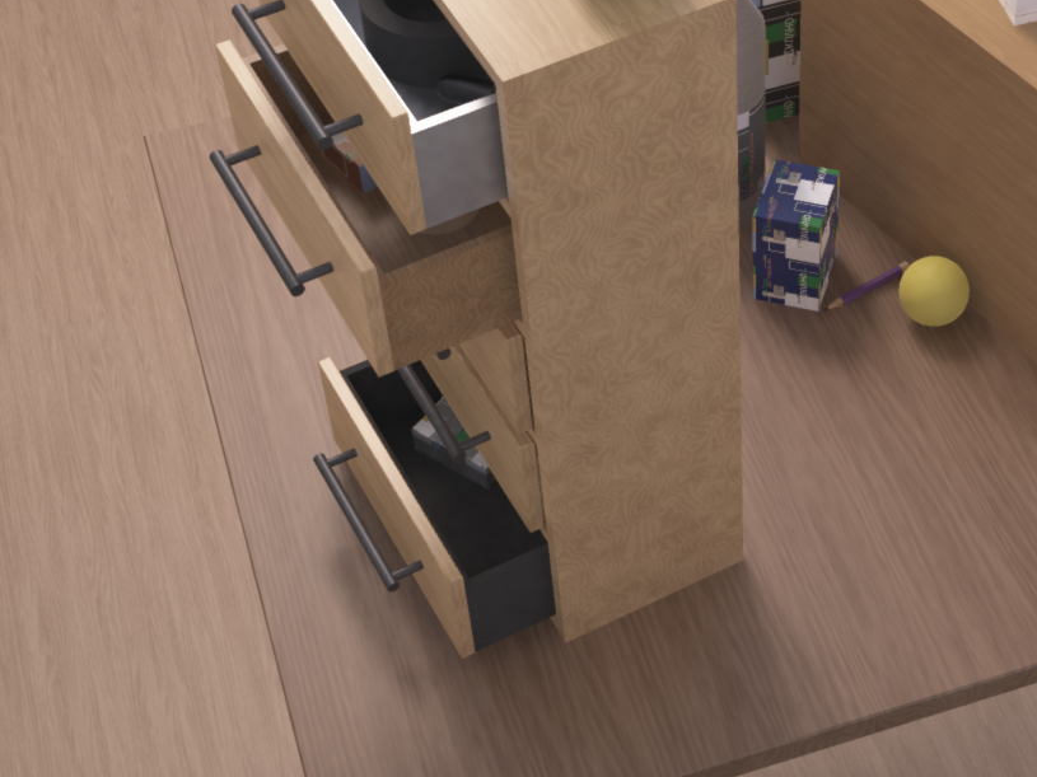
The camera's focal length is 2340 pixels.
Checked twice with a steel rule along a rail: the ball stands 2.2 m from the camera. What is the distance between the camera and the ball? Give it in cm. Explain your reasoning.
Depth = 220.0 cm, as given
Answer: 220.0 cm
